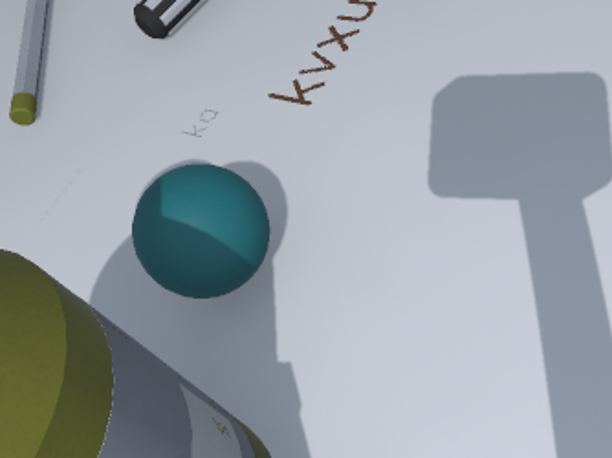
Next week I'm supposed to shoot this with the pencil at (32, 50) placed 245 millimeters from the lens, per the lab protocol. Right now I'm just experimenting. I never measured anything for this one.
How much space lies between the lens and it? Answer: 320 millimeters
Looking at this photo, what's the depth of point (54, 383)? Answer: 102 millimeters
